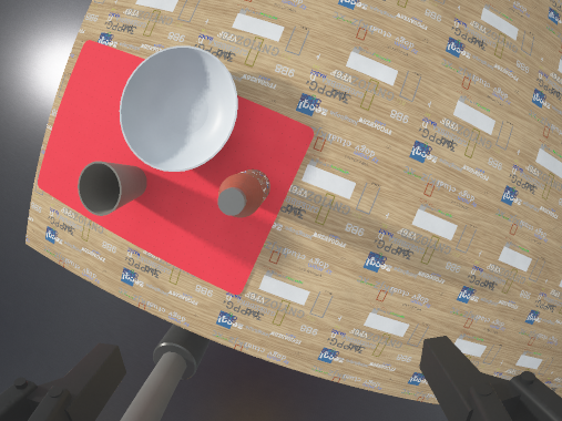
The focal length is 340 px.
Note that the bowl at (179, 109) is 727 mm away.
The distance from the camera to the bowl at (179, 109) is 727 mm.
